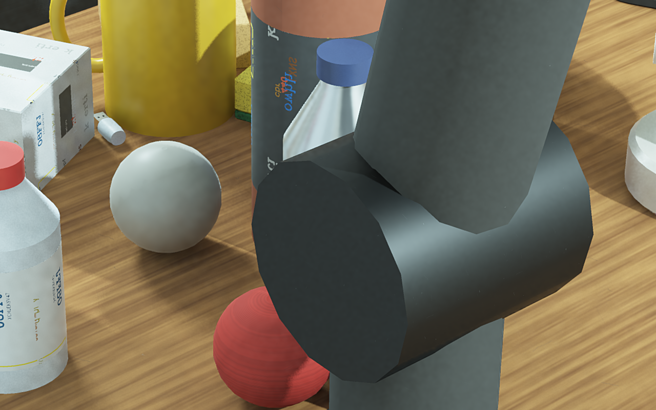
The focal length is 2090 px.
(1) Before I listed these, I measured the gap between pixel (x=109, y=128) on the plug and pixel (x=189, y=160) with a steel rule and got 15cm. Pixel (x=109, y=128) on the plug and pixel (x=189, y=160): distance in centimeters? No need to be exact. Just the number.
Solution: 15
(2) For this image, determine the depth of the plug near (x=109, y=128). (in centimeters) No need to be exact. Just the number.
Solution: 136
